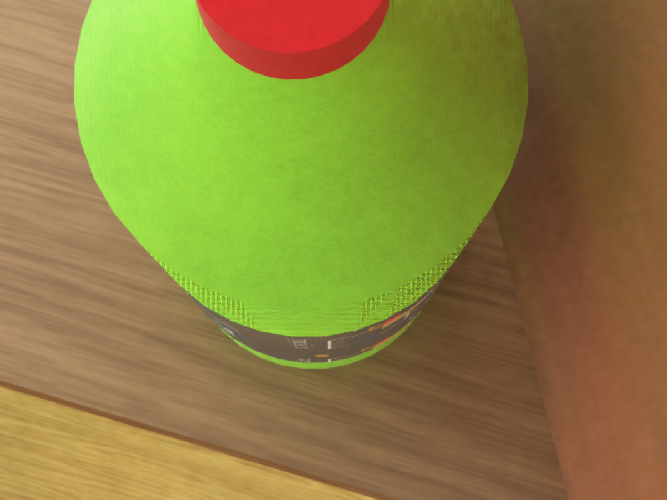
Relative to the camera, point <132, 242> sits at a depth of 0.52 metres.
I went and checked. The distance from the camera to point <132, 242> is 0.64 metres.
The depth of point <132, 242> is 0.64 metres.
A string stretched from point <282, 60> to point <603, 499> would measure 0.32 metres.
